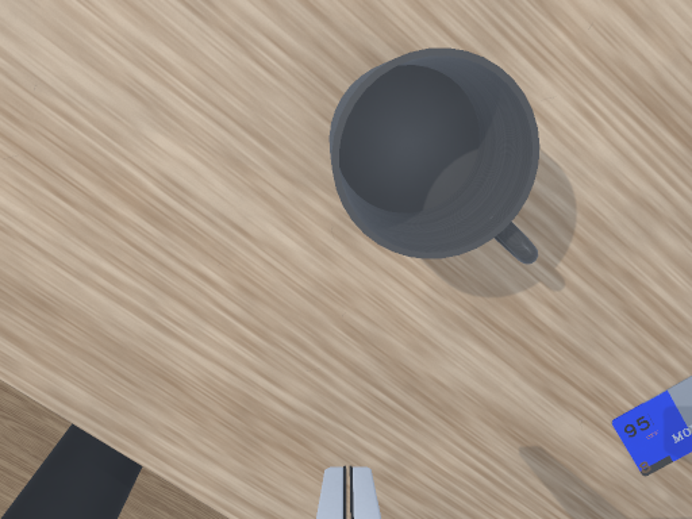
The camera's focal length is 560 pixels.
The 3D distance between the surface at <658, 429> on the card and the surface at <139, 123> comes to 38.3 centimetres.
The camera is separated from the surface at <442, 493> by 39.1 centimetres.
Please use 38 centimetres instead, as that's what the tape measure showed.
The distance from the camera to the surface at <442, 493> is 38 centimetres.
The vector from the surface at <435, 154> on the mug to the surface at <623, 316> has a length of 15.8 centimetres.
